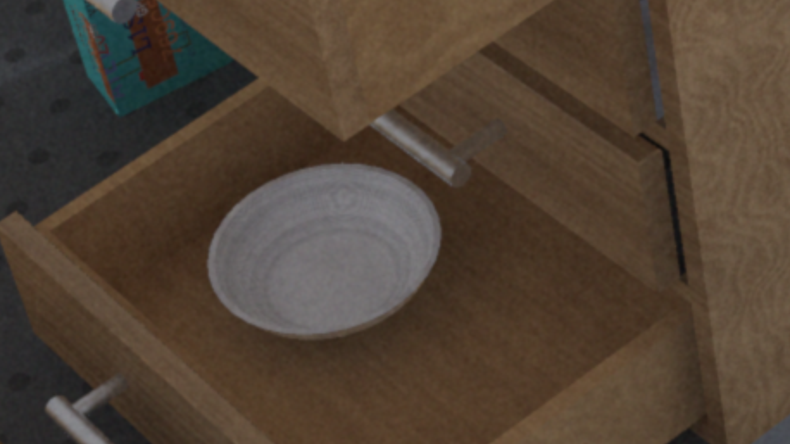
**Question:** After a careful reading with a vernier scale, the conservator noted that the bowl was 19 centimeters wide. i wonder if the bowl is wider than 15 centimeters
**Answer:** yes

